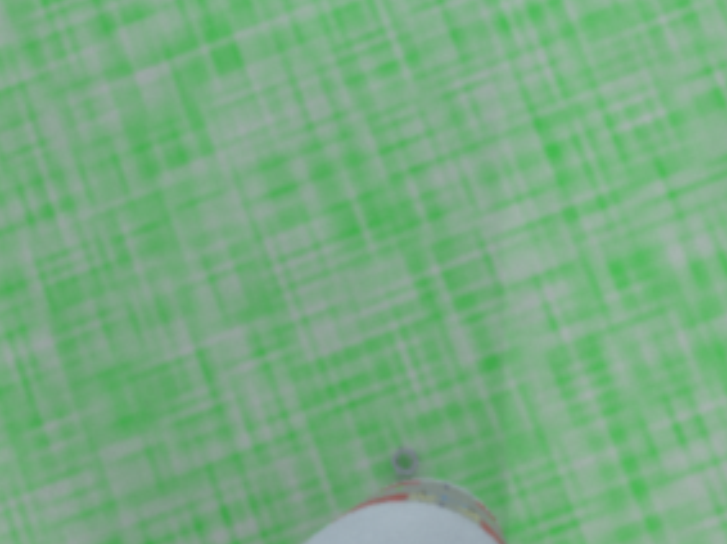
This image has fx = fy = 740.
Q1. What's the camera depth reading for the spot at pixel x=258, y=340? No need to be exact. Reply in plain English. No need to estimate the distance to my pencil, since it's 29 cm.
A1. Approximately 30 cm.

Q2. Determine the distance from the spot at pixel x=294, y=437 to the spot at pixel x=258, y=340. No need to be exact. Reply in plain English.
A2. That's roughly 4 cm.

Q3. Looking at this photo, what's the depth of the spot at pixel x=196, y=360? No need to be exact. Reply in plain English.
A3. The spot at pixel x=196, y=360 sits about 30 cm away.

